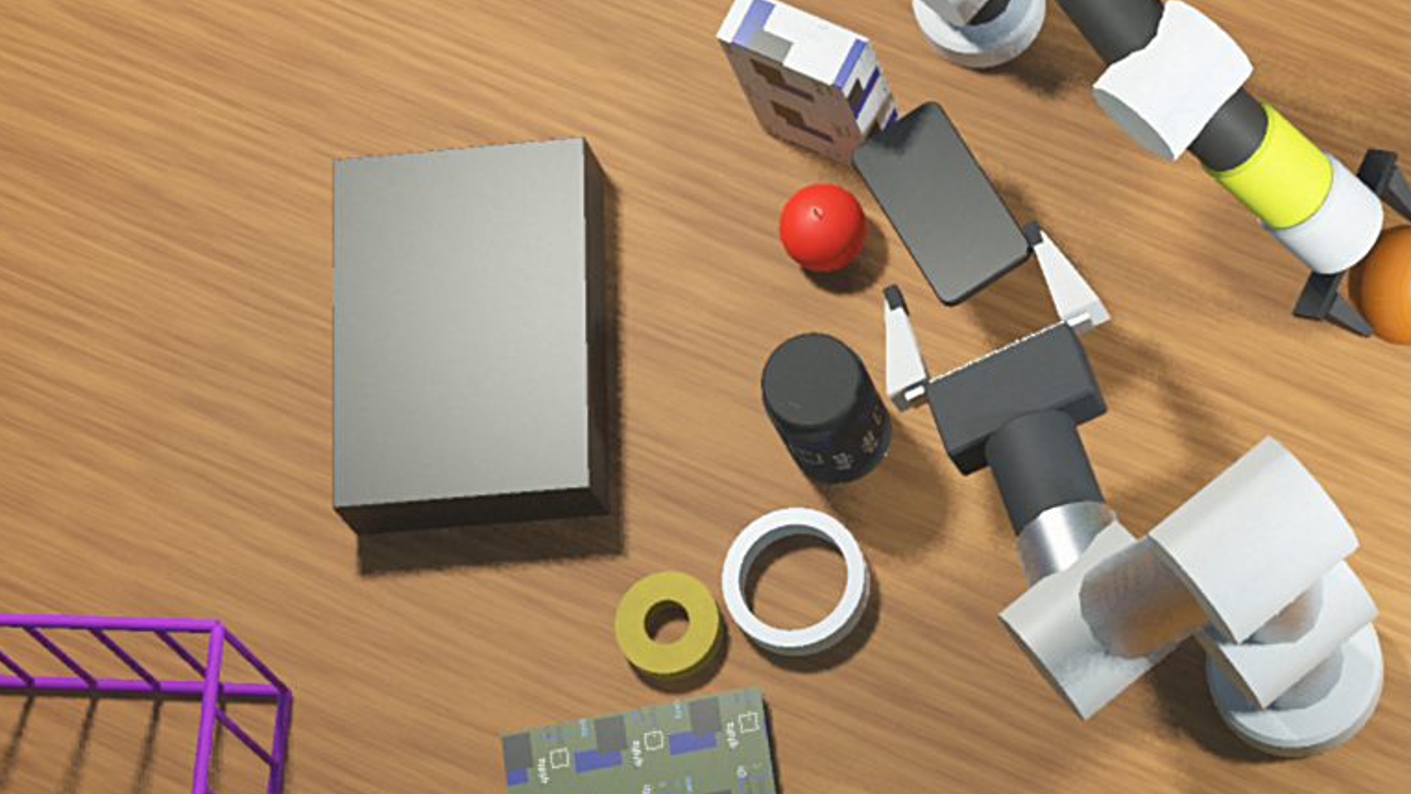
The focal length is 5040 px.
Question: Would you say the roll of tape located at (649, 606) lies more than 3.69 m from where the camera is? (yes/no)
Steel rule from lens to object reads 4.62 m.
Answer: Yes.

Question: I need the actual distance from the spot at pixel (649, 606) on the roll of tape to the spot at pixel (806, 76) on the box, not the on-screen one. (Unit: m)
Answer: 0.51

